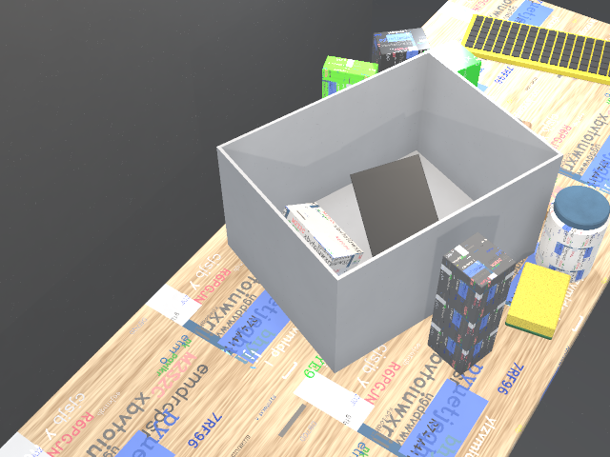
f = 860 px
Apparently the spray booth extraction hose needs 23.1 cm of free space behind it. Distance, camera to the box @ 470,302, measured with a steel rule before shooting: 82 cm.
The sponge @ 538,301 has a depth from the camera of 94.2 cm.
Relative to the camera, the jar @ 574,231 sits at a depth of 92.1 cm.
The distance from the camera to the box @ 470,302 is 82 cm.
